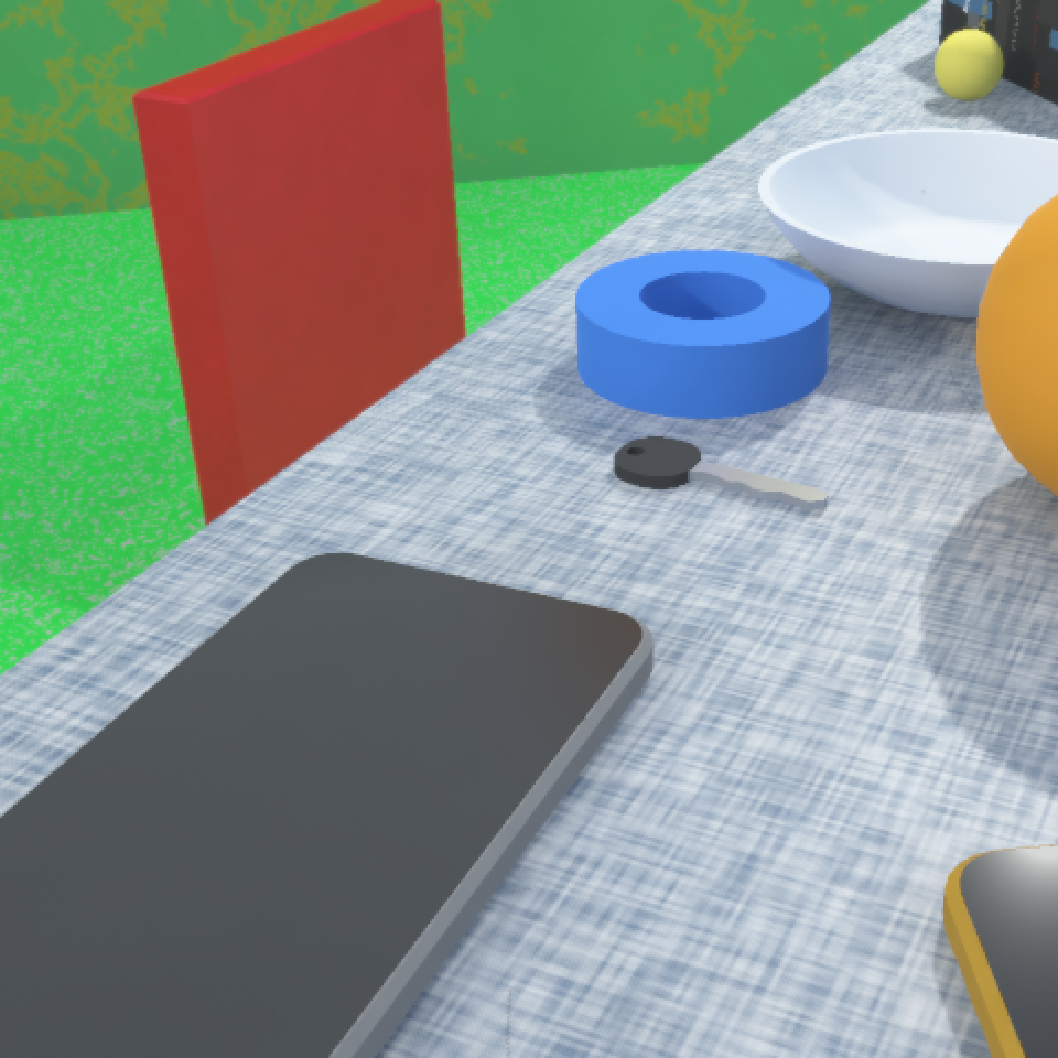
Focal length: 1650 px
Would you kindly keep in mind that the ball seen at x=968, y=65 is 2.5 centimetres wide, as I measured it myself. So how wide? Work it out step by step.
Actual size = 2.5 cm, as given
Answer: 2.5 cm
